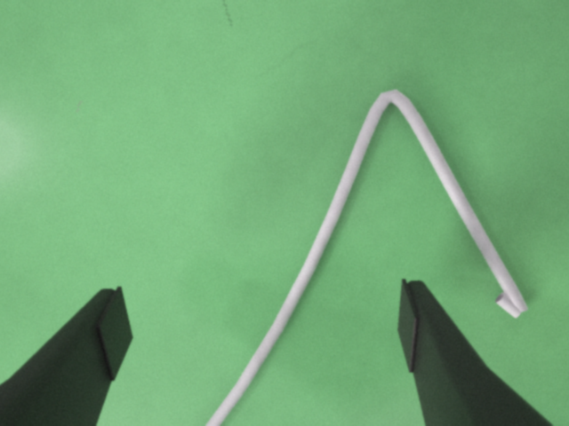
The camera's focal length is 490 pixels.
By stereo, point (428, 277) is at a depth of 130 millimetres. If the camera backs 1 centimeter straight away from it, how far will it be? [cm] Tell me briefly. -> That would be 14 centimeters.
